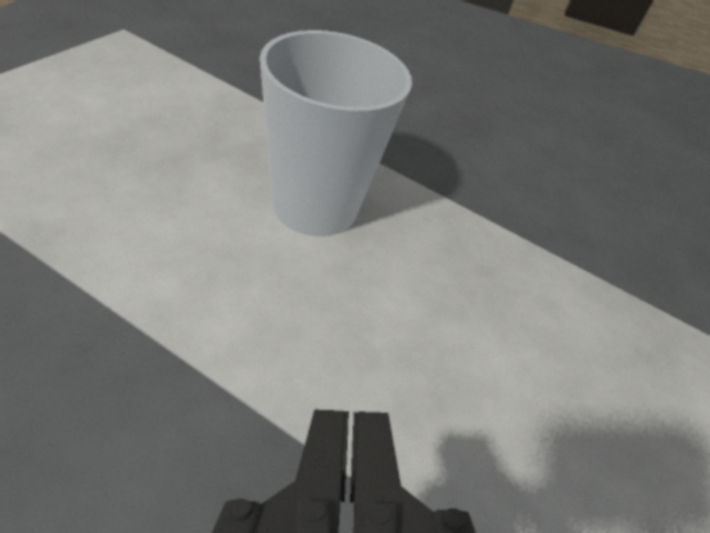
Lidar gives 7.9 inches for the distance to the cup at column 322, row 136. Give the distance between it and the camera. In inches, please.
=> 7.9 inches
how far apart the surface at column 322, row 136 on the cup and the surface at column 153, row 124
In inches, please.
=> 5.1 inches
